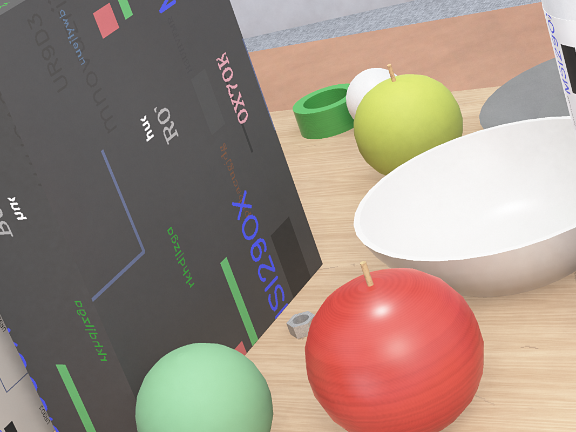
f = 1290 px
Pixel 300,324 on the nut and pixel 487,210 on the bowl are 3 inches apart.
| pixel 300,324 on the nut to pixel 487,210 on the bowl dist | 3 inches. |
